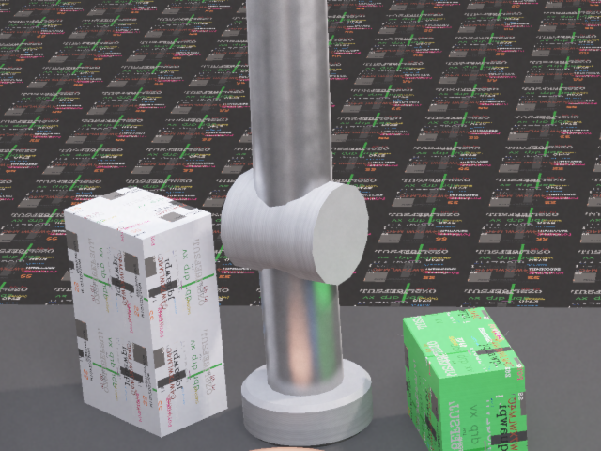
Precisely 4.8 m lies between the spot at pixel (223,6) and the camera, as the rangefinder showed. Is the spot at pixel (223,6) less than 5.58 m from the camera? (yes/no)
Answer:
Yes.
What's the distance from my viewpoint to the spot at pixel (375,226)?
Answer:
Around 3.7 m.
